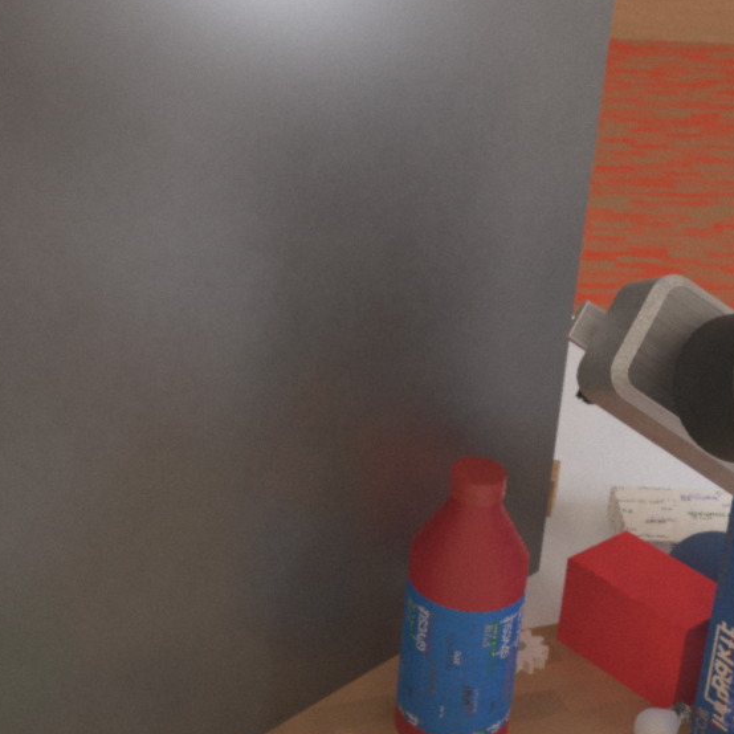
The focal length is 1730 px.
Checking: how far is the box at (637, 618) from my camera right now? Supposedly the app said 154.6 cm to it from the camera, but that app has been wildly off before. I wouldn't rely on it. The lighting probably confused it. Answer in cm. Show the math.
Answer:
Physical size ≈ 9.4 cm
Edges: (566, 573), (702, 655)
Size in pixels = √((702 - 566)² + (655 - 573)²) = 159 px
Distance = focal length · physical size / size in pixels = 1730 · 9.4 / 159 = 102.3 cm
